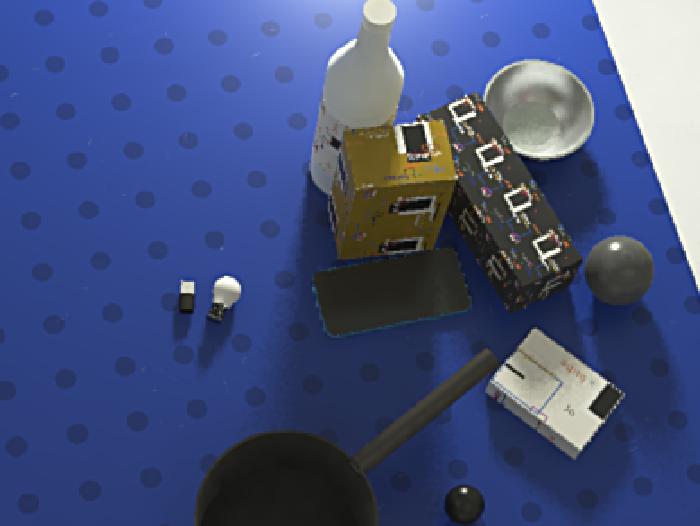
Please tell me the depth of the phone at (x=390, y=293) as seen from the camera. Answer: 6 feet
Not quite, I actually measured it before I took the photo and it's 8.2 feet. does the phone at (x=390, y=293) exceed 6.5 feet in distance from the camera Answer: yes
